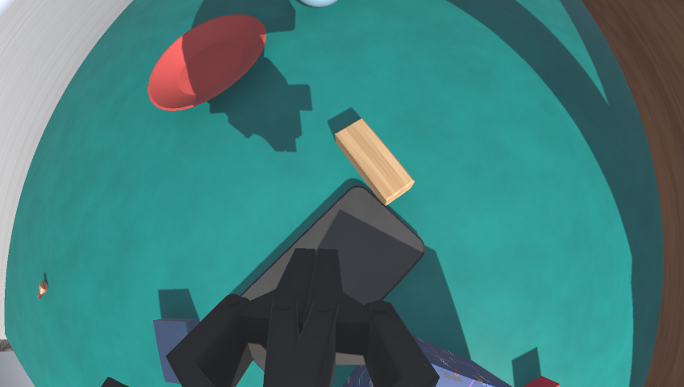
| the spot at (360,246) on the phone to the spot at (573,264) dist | 20.4 centimeters |
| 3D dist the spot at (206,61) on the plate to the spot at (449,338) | 37 centimeters |
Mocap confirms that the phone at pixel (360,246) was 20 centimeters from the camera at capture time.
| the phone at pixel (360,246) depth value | 20 centimeters |
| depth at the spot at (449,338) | 18.1 centimeters |
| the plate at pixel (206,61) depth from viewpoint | 28.1 centimeters |
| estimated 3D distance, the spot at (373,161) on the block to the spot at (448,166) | 7.2 centimeters |
